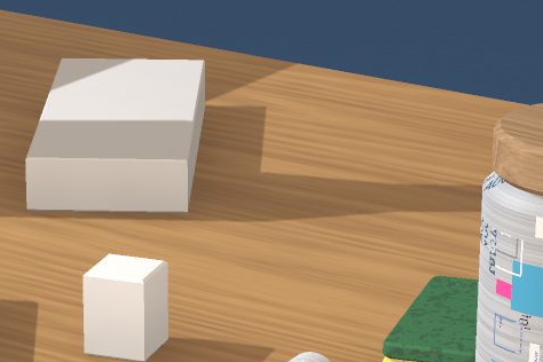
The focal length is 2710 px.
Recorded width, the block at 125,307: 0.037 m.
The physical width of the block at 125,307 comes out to 0.037 m.
